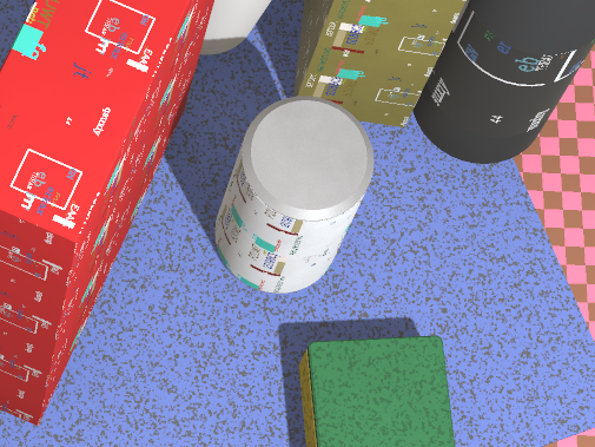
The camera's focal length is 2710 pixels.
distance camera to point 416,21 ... 135.4 cm.
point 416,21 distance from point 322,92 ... 10.9 cm.
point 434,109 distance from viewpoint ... 145.2 cm.
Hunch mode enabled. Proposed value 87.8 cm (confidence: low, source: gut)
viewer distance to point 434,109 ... 145.2 cm.
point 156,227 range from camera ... 144.2 cm.
